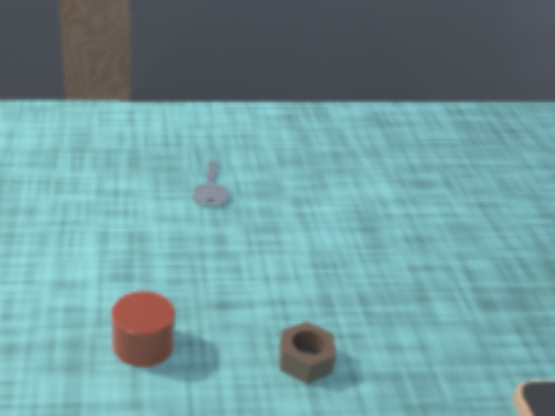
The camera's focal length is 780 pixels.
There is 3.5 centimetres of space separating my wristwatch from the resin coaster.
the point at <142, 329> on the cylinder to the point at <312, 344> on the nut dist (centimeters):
8.7
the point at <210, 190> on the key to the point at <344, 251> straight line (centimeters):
9.4
